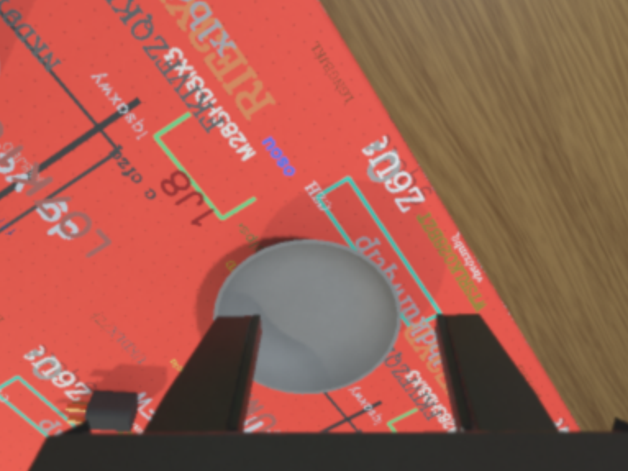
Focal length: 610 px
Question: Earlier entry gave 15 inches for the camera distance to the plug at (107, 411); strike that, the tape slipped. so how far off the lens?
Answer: It's roughly 19.5 inches from the lens.

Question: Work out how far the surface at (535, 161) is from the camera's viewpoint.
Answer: It's 53.2 inches away.

